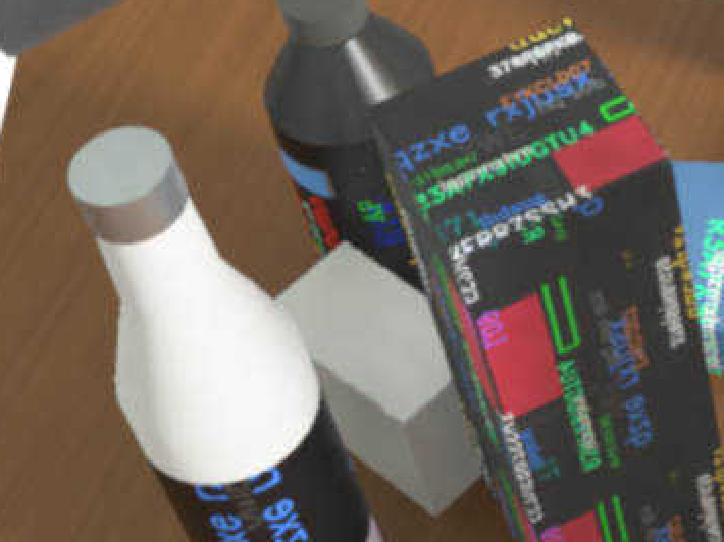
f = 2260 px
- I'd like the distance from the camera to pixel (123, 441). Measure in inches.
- 34.8 inches
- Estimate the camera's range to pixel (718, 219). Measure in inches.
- 33.6 inches
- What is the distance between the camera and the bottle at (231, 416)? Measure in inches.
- 27.3 inches
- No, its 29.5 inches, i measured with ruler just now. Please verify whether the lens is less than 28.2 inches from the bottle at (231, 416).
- nope
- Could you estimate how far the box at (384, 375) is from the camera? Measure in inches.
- 34 inches
